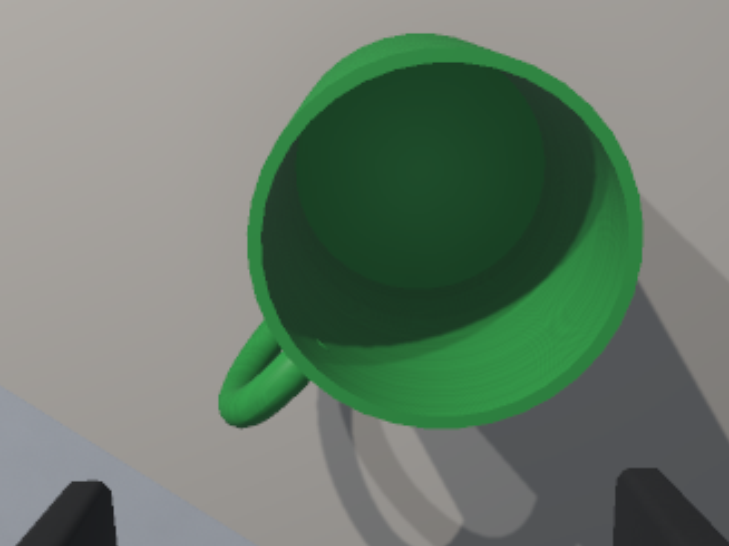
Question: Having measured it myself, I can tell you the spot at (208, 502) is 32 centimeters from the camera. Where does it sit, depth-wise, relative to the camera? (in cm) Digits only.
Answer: 32

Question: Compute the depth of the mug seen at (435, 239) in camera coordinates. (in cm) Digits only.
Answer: 29

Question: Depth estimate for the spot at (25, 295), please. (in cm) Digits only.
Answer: 30

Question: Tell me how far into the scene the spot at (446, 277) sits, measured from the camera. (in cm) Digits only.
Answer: 29

